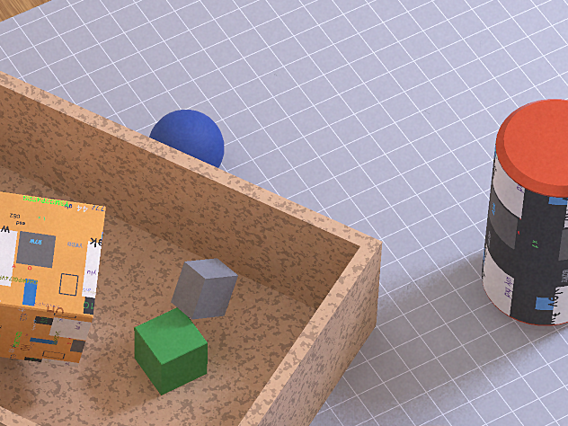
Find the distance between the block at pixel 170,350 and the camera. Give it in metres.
Roughly 2.09 m from the viewpoint.
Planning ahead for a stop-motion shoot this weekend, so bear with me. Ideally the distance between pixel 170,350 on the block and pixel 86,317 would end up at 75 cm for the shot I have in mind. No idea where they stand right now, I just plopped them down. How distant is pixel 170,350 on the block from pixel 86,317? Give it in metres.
Just about 0.08 m.
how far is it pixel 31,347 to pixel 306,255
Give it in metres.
About 0.16 m.
